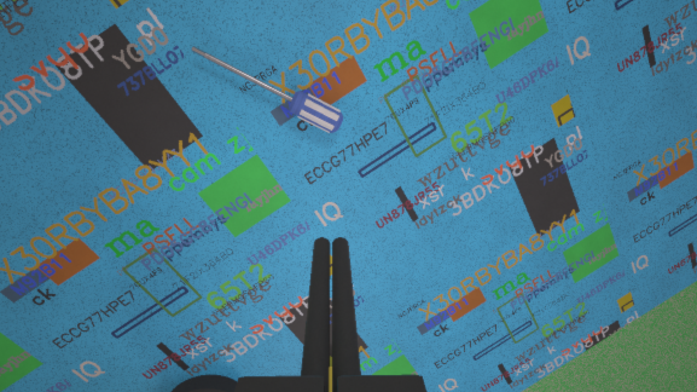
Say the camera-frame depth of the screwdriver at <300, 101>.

9.4 inches.

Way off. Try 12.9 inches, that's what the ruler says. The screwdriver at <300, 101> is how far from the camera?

12.9 inches.

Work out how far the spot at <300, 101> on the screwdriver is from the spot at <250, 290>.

10.3 inches.

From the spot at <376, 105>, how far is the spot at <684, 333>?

139.1 inches.

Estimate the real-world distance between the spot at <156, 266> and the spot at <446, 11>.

18.7 inches.

